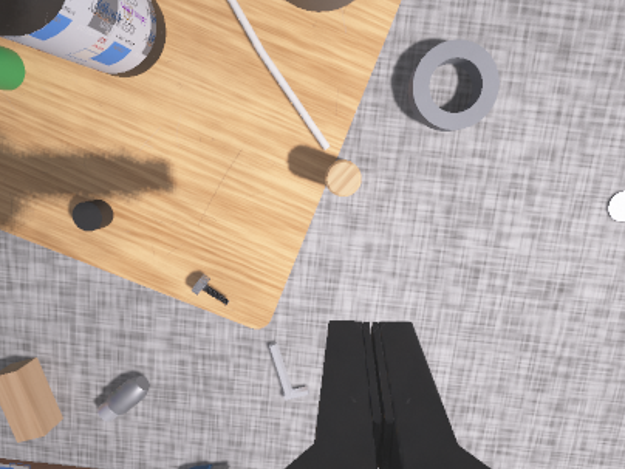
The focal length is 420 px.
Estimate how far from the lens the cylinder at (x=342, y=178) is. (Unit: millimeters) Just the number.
242

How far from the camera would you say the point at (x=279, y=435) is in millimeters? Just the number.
325

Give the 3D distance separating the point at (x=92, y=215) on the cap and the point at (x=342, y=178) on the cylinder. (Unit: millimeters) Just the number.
169

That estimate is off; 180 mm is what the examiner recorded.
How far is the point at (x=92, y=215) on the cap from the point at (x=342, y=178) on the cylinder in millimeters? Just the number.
180

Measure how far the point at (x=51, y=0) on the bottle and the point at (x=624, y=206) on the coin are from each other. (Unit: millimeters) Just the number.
361

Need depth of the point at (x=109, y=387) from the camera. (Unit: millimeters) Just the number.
347

